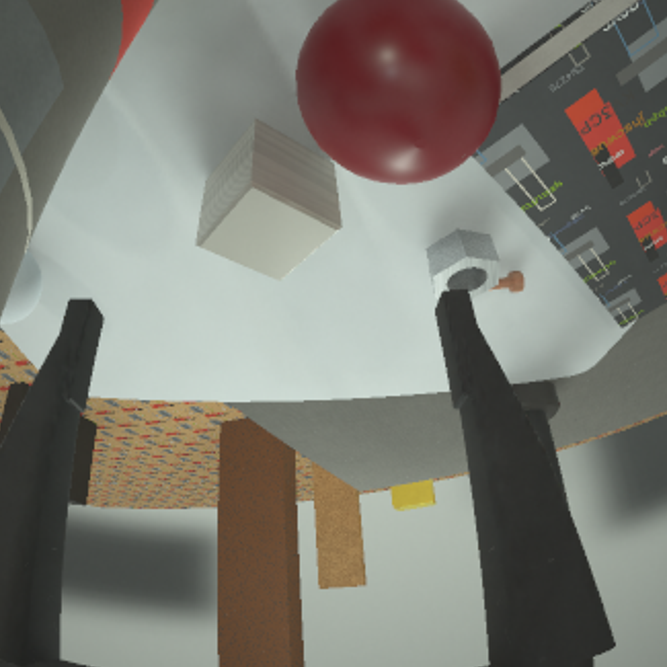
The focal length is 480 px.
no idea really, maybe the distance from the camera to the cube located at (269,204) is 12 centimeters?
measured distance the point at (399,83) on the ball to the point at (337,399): 30 centimeters
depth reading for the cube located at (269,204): 14 centimeters
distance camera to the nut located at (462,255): 21 centimeters
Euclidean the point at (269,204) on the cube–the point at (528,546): 12 centimeters
